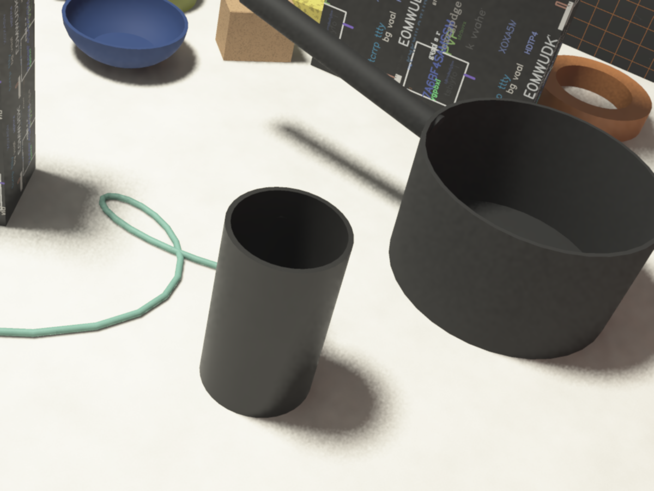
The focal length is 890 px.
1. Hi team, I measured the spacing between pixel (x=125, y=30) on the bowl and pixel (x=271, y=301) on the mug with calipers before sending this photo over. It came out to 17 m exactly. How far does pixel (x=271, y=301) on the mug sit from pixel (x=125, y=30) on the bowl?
About 17 inches, going by the photo. Is 17 m a typo?
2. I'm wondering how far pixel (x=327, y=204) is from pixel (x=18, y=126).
8.7 inches
